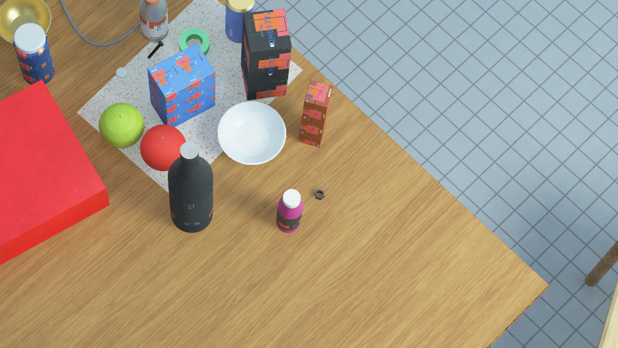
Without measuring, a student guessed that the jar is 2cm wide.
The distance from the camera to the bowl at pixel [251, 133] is 253cm.
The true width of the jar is 6cm.
